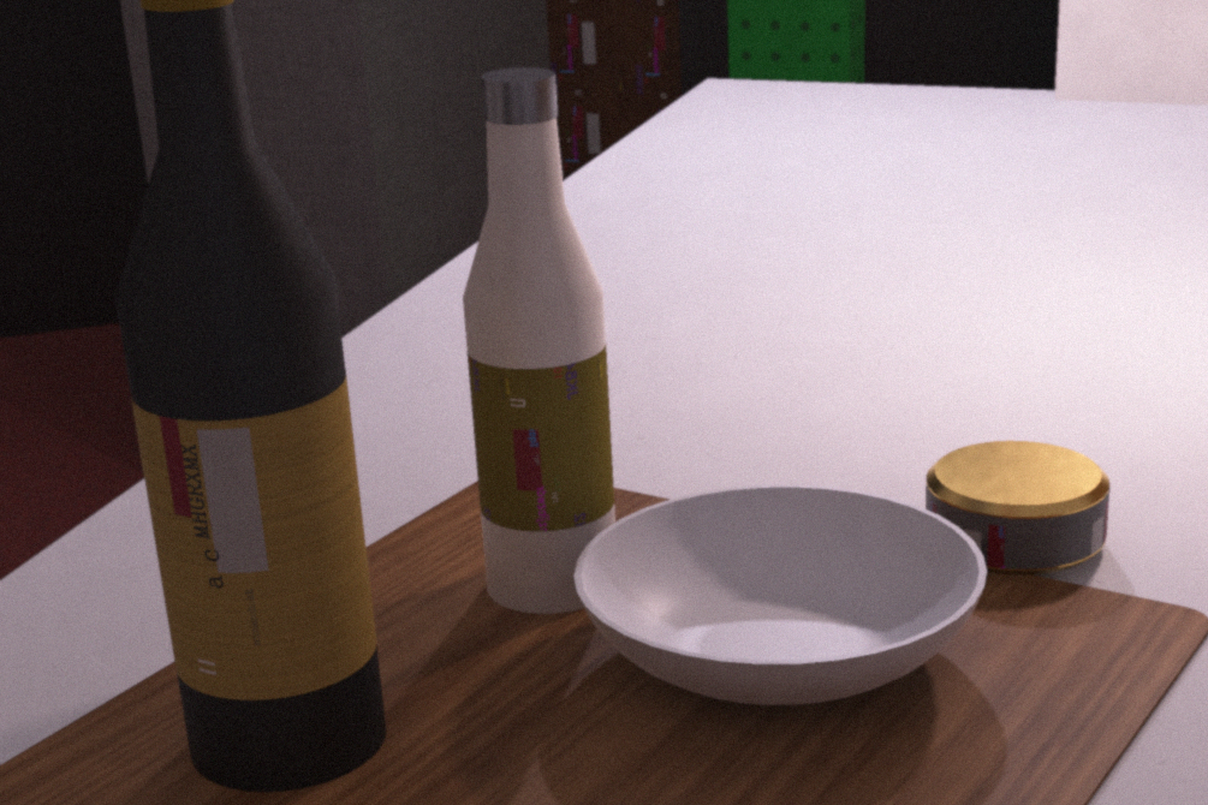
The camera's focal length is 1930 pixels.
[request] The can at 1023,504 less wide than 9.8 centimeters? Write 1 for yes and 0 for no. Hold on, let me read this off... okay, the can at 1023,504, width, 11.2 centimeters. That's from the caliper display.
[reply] 0.
